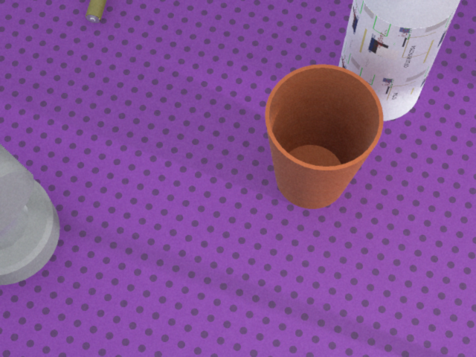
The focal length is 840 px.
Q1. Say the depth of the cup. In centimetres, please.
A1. ~70.9 cm.

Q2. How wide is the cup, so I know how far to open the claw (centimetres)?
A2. ~8.4 cm.

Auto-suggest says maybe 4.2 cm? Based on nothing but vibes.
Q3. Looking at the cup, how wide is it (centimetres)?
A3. ~8.4 cm.

